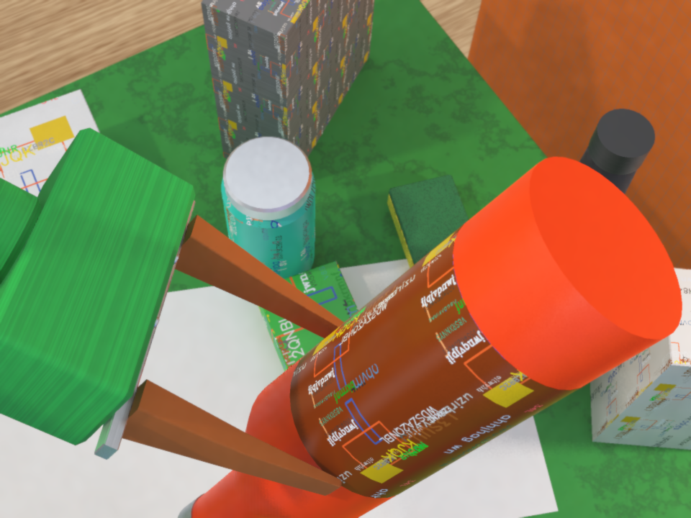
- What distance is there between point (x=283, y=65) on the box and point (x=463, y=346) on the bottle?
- Approximately 0.374 m.
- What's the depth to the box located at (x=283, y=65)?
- Approximately 0.664 m.
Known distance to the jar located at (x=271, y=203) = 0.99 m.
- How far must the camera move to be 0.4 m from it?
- It works out to 0.59 m.
